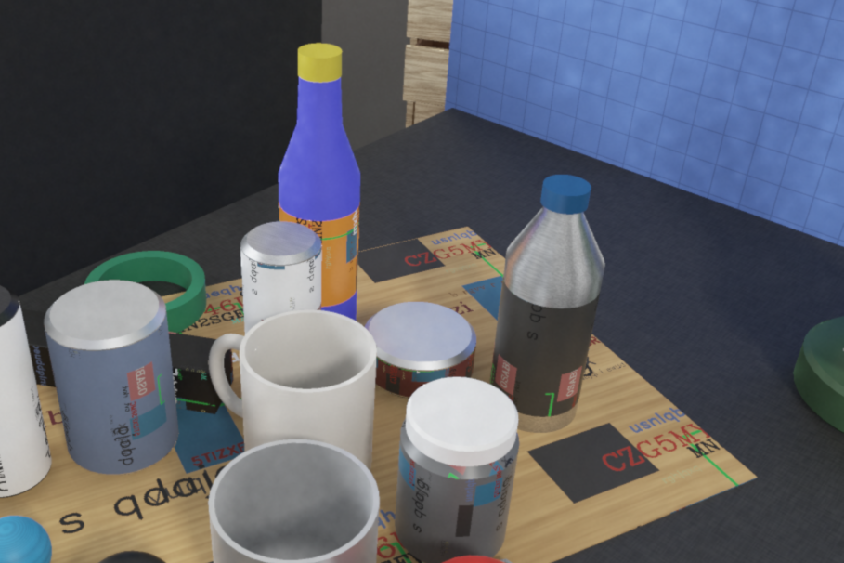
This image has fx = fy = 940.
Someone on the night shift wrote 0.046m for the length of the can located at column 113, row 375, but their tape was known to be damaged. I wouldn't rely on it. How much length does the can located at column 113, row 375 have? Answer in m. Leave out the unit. 0.126
